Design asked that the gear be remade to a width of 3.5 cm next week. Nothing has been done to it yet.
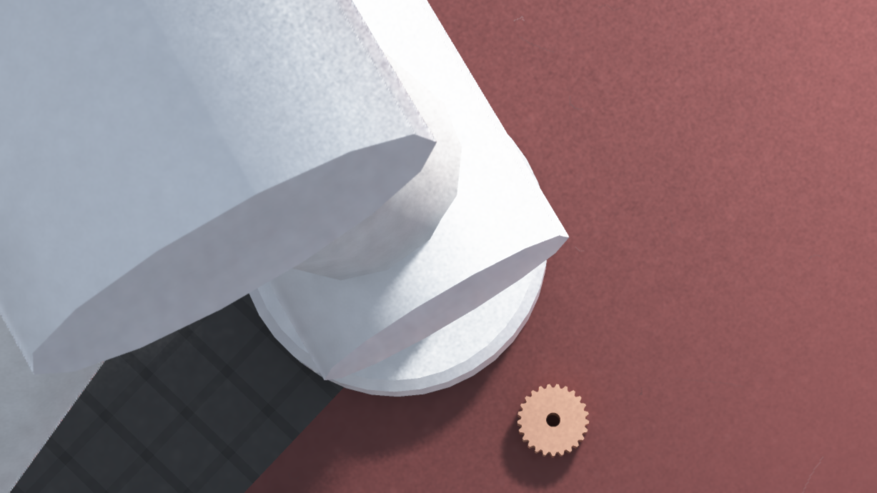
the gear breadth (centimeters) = 2.7
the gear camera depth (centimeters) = 83.7
